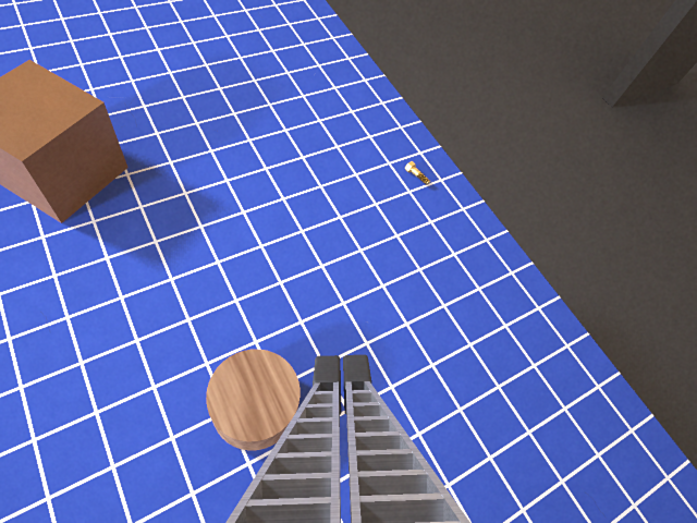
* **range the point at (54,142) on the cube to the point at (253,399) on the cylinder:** 0.184 m
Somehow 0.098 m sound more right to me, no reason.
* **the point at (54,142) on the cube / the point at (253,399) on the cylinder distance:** 0.184 m
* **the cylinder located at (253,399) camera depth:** 0.245 m
